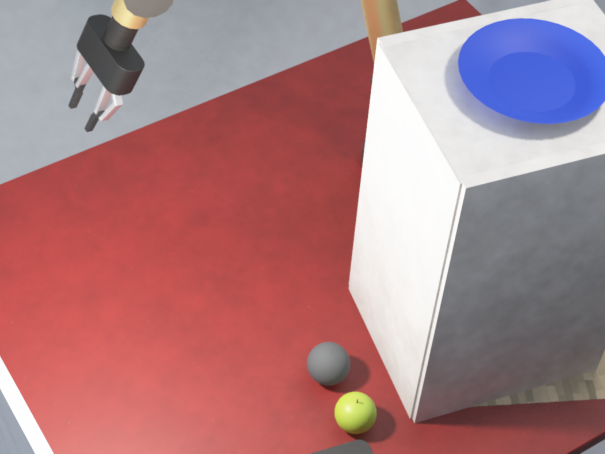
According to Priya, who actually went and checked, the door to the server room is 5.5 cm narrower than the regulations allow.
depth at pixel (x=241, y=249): 206 cm
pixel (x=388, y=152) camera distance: 166 cm
